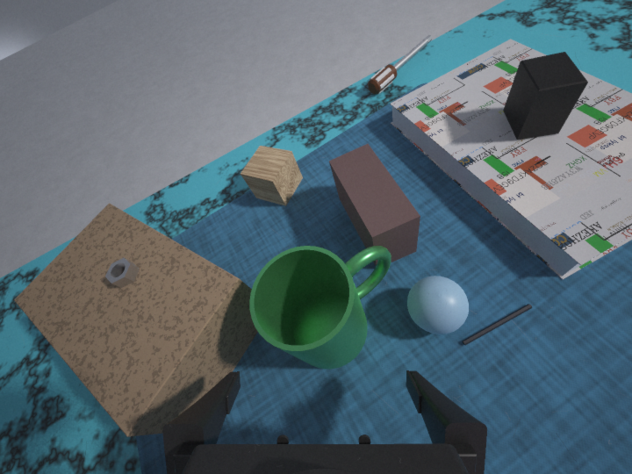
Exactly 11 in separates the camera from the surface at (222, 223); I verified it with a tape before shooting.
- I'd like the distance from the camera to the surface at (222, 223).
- The camera is 11 in from the surface at (222, 223).
